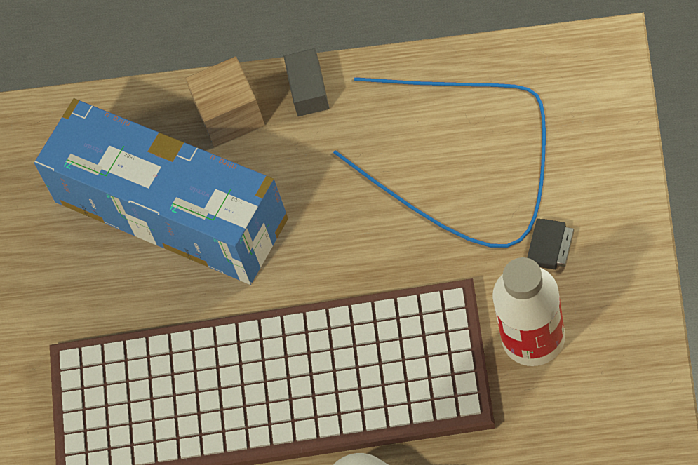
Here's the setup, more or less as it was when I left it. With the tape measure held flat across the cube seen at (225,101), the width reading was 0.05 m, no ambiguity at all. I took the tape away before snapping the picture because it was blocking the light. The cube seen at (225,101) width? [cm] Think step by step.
Real size = 5.0 cm (given)
There's nothing to calculate: the width is 5.0 cm.
